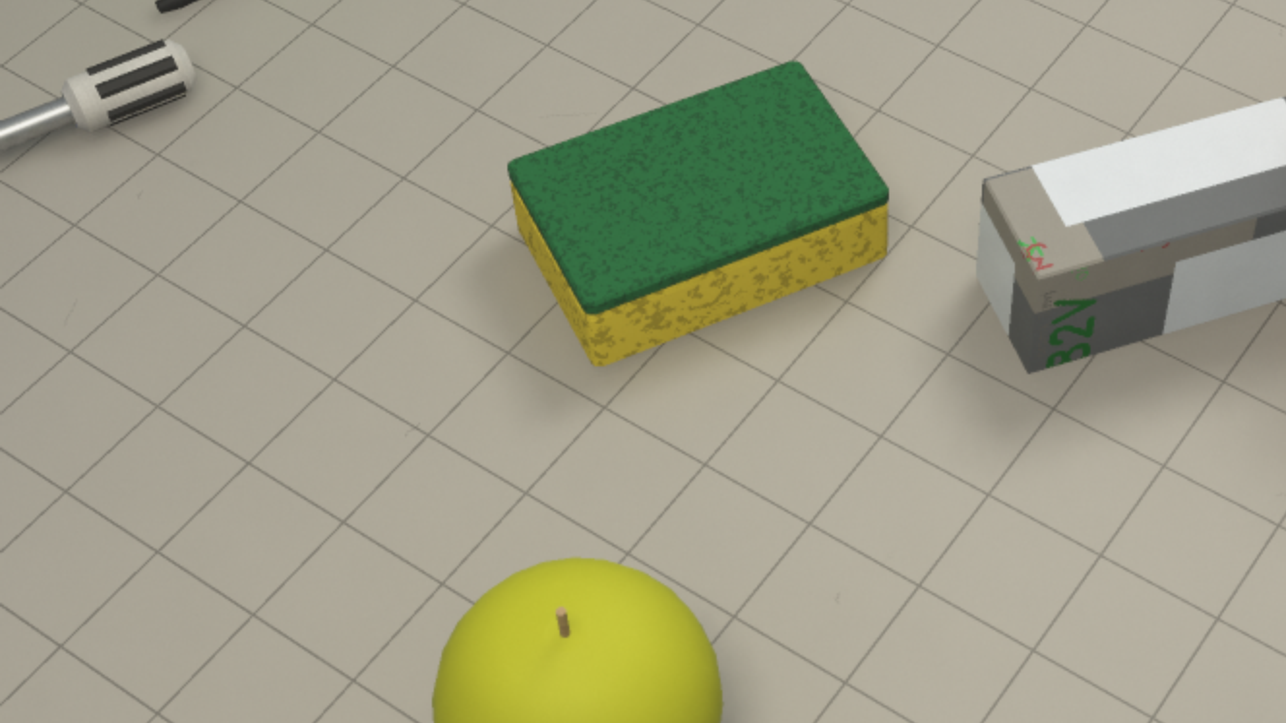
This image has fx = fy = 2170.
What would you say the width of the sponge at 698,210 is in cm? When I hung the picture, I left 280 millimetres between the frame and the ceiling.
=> 7.1
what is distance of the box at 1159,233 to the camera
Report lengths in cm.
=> 63.2
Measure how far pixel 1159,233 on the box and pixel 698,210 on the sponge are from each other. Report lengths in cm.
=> 13.8
